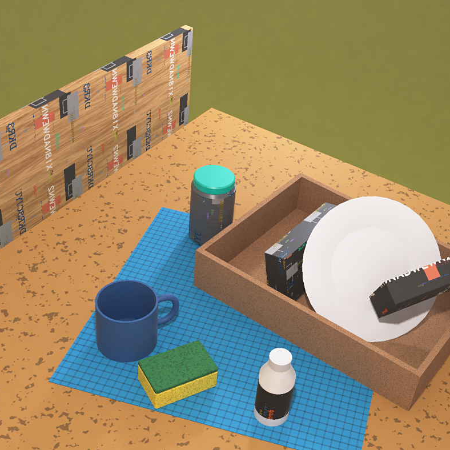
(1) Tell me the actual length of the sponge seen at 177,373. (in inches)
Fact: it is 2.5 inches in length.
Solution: 2.5 inches.
